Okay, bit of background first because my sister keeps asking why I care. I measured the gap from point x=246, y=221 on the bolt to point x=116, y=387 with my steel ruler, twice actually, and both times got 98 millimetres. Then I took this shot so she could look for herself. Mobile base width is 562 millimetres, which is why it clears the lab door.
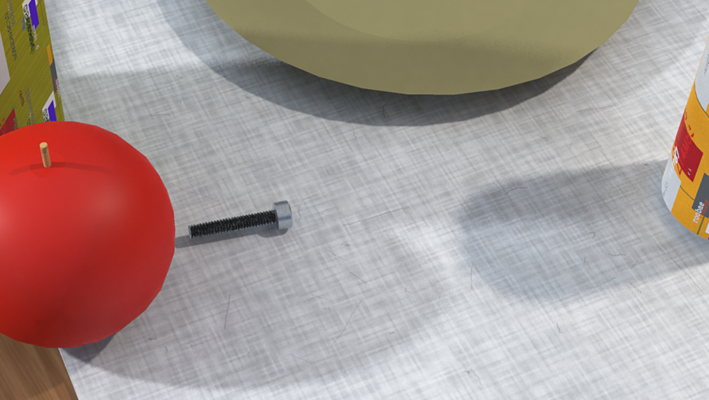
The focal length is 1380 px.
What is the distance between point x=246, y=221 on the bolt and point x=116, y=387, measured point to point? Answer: Straight-line distance, point x=246, y=221 on the bolt to point x=116, y=387: 98 millimetres.
